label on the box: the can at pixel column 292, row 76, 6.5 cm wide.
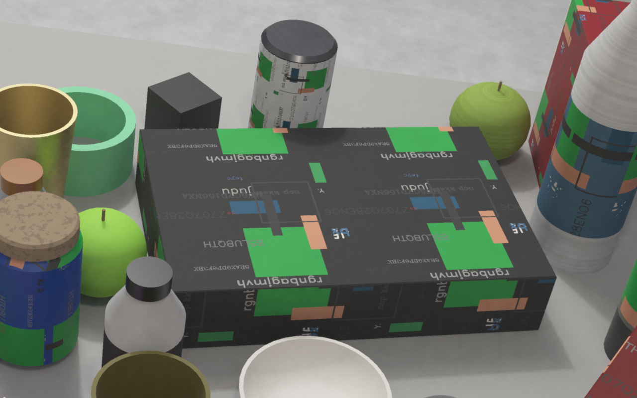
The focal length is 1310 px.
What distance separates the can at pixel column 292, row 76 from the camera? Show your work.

Physical size ≈ 6.5 cm (as stated)
Endpoints: (255, 71), (331, 82)
Size in the image = sqrt((331 - 255)^2 + (82 - 71)^2) = 77 px
Distance from the camera = focal length * physical size / size in the image = 1310 * 6.5 / 77 = 110.6 cm
